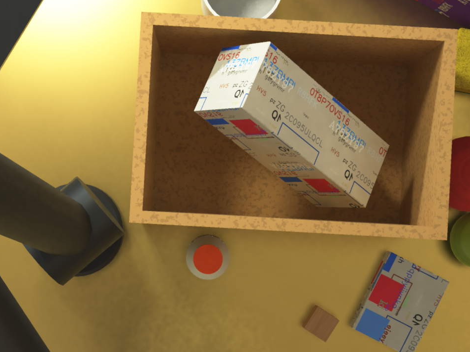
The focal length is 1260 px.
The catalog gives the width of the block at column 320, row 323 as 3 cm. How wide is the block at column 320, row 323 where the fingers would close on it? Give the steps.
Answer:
Real span ~ 3.0 cm (from the question)
So the width is 3.0 cm.
